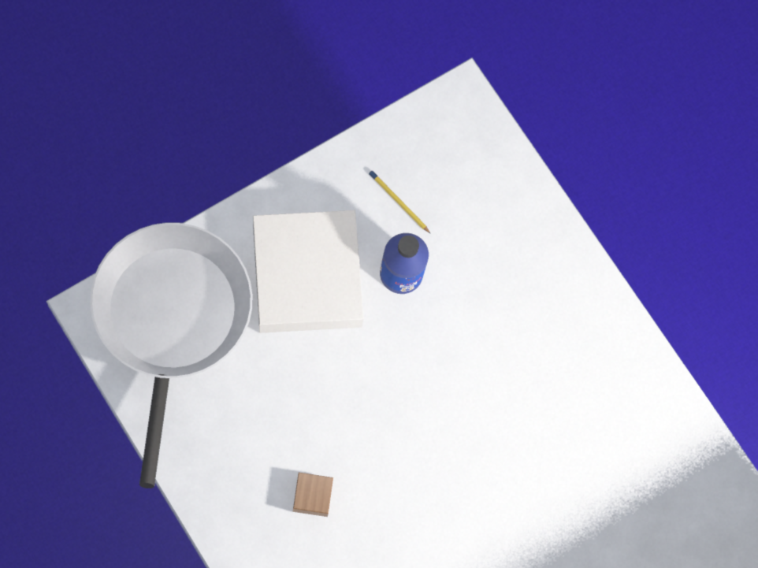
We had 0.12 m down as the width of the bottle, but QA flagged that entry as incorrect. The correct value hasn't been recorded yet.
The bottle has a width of 0.06 m.
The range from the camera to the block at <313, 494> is 2.79 m.
